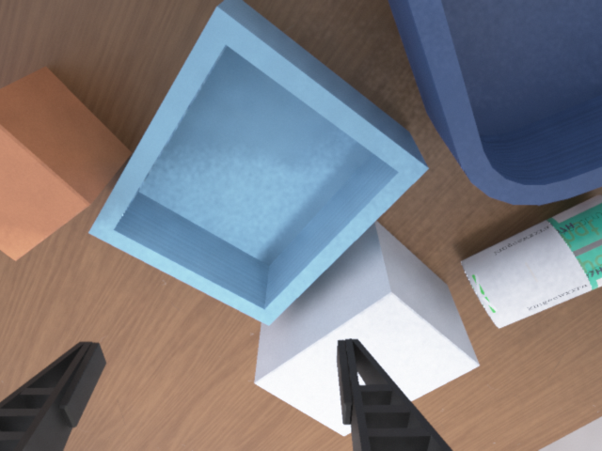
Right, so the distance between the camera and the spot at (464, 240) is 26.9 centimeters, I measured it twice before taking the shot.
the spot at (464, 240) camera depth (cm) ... 26.9
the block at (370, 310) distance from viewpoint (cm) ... 21.2
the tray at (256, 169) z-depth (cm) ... 23.8
